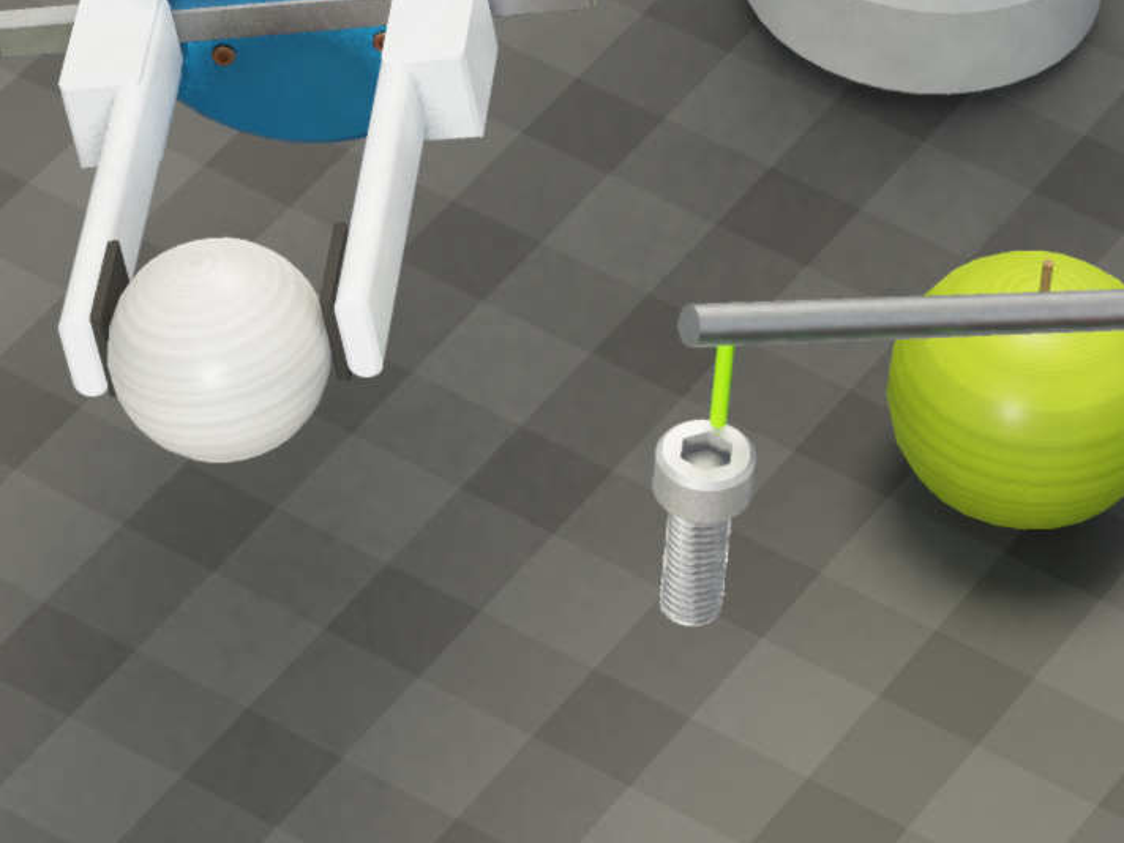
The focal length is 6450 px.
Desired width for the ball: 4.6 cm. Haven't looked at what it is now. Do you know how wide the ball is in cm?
4.1 cm

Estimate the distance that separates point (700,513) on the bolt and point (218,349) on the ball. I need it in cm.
9.6 cm

